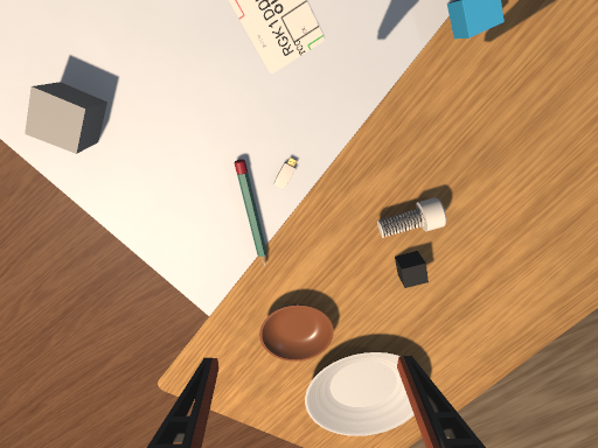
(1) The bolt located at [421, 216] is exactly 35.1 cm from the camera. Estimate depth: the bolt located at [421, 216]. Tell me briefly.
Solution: Depth: 35.1 cm.
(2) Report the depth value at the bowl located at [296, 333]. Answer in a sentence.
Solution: That's 43.5 cm.
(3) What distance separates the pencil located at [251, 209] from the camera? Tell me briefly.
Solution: Depth: 35.1 cm.
